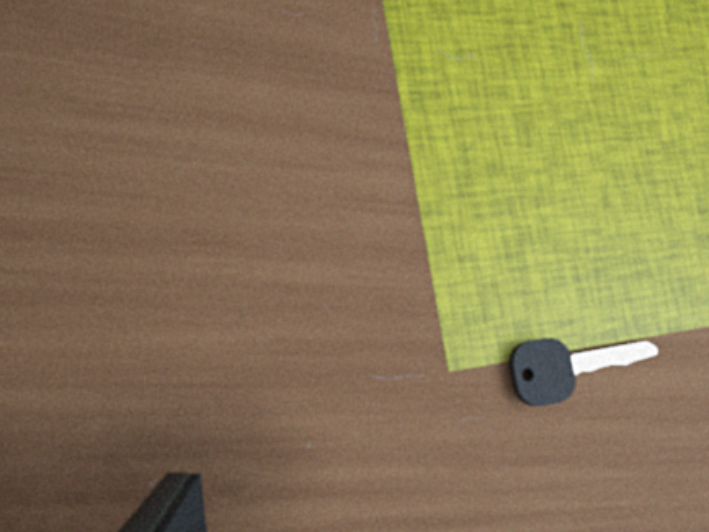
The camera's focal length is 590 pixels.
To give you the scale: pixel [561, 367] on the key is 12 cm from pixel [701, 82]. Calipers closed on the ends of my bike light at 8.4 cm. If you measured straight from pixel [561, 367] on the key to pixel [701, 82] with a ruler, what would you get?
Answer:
12 cm
